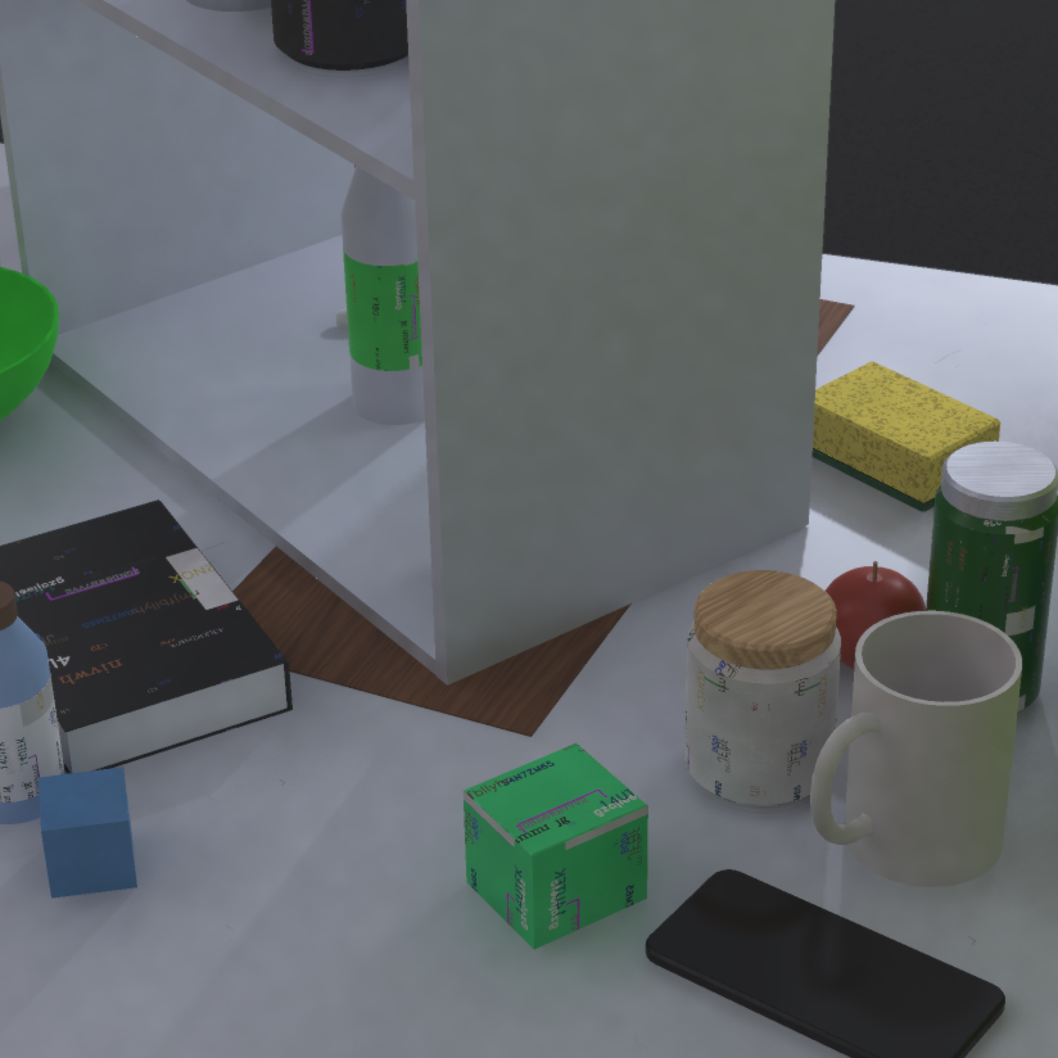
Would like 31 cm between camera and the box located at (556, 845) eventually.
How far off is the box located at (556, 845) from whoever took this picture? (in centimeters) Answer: Roughly 128 cm from the viewpoint.
